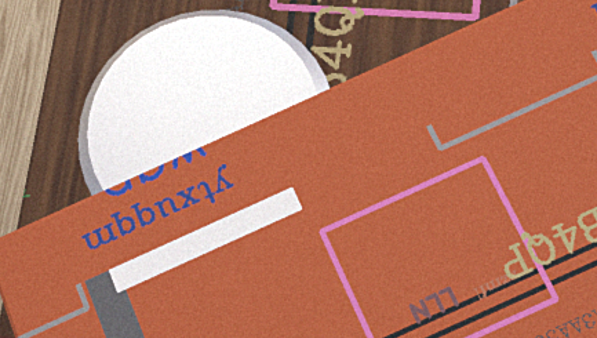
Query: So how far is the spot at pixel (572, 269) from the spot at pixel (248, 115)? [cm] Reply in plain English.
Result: That's roughly 14.5 centimeters.
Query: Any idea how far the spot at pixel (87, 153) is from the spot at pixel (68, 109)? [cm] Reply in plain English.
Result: Estimated: 13.2 centimeters.
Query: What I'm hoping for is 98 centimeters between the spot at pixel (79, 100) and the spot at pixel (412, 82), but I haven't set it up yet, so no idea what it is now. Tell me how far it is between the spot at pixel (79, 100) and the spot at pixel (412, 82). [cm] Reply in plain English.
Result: Roughly 26.7 centimeters in a straight line.
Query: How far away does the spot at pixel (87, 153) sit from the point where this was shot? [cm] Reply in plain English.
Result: 31.9 centimeters.
